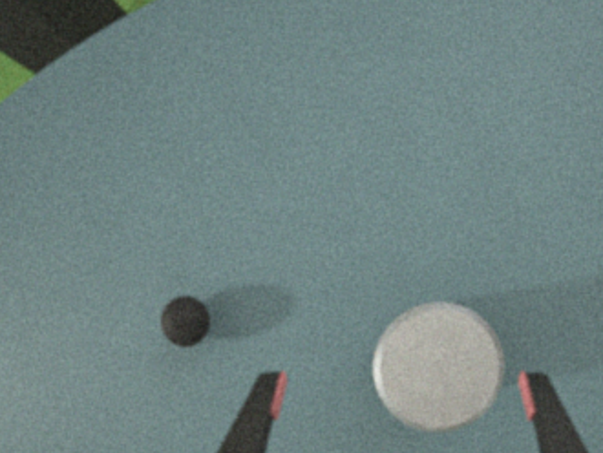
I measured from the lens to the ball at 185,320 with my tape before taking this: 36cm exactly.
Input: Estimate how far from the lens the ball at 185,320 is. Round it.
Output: 36cm
